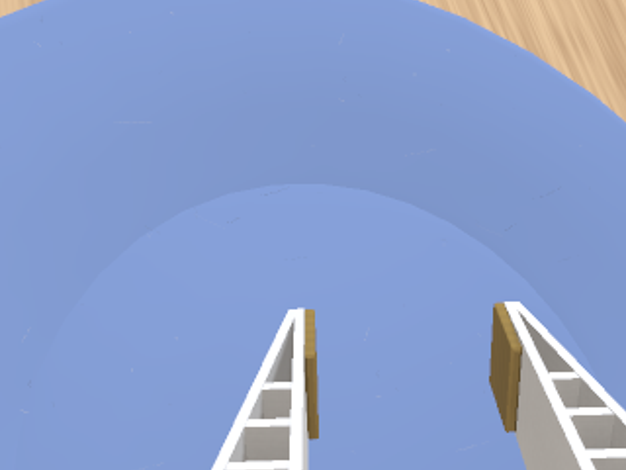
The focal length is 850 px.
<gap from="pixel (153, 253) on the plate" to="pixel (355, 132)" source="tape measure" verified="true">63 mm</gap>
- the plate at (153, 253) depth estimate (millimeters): 189
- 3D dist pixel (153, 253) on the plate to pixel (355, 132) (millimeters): 63
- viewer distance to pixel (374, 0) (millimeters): 223
